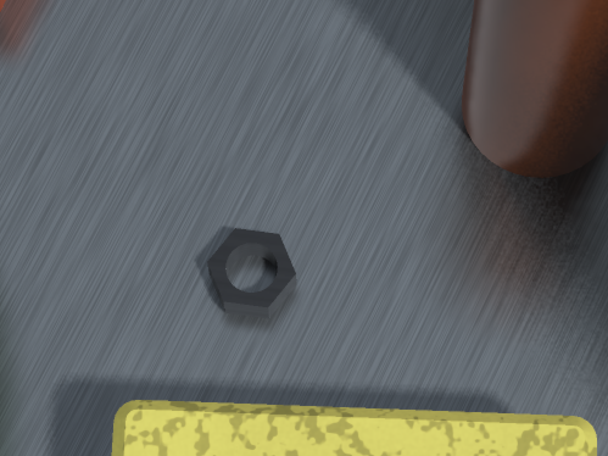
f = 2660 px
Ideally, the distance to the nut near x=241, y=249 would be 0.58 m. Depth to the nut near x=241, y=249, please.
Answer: Approx. 0.442 m.
